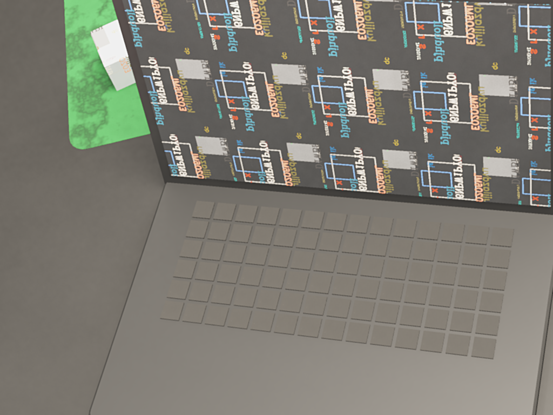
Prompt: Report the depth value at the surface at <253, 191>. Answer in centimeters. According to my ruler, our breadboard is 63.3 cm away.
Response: 101.4 cm

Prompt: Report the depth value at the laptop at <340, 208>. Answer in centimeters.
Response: 98.6 cm

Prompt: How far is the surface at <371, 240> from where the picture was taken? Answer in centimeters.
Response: 96.2 cm

